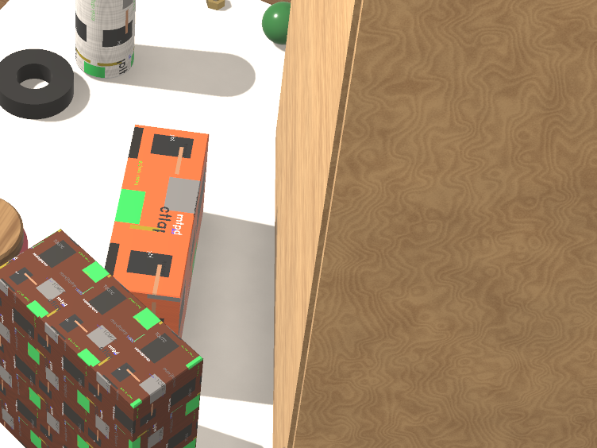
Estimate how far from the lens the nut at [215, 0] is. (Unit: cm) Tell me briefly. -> Approximately 176.5 cm.
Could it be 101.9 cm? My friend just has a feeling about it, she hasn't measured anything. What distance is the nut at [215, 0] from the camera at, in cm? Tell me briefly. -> Around 176.5 cm.
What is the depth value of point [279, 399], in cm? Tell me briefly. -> 138.6 cm, roughly.
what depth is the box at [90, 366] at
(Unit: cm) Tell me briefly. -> About 124.8 cm.
